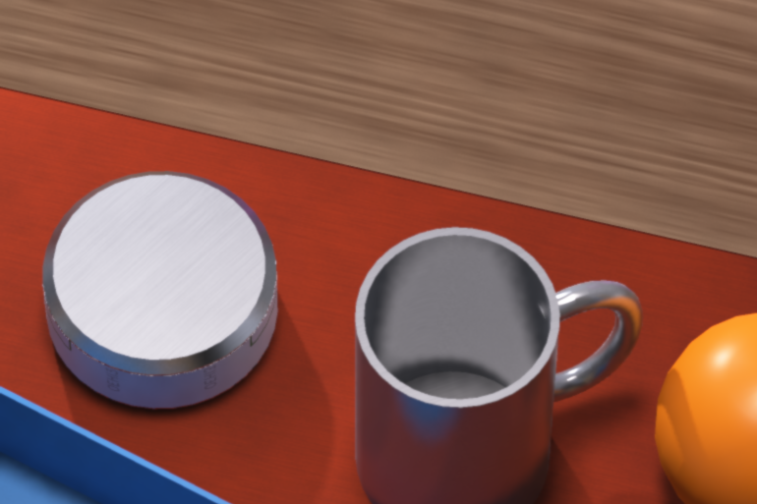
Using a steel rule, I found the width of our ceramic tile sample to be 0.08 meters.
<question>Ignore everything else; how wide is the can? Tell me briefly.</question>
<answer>0.08 meters wide.</answer>
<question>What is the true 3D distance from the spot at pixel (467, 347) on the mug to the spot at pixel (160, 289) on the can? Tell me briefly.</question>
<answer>About 0.11 meters, straight-line.</answer>
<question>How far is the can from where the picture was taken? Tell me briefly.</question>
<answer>Somewhere near 1.8 meters.</answer>
